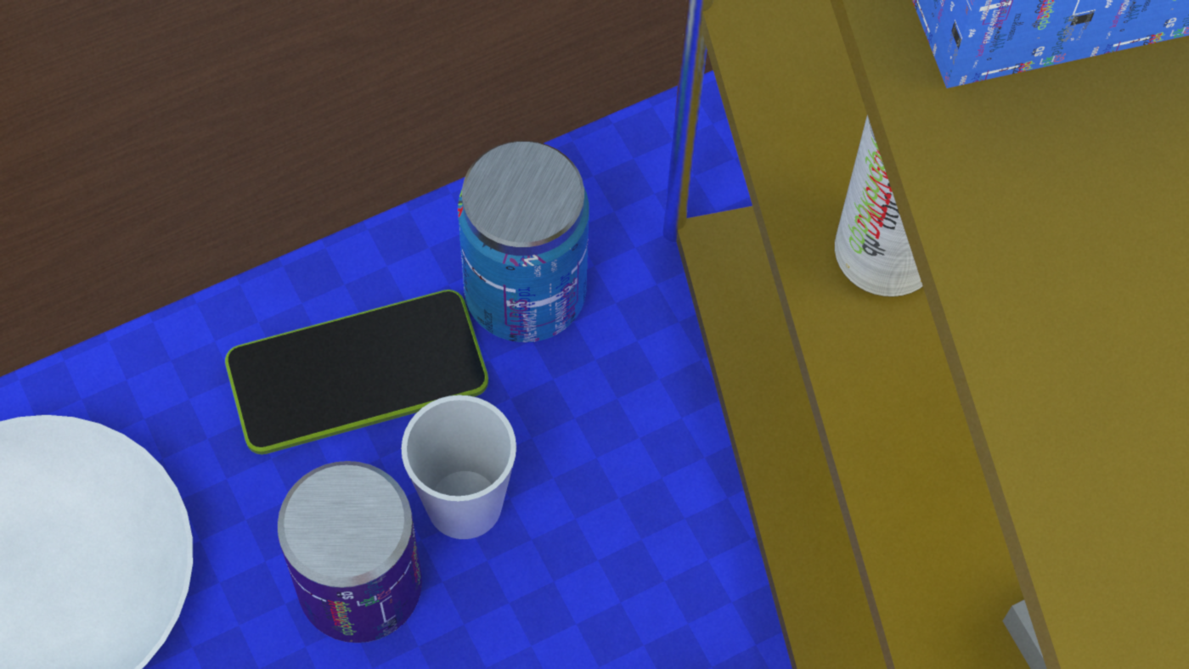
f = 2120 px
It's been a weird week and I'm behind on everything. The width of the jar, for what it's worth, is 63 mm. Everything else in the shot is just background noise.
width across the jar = 63 mm
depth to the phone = 1117 mm
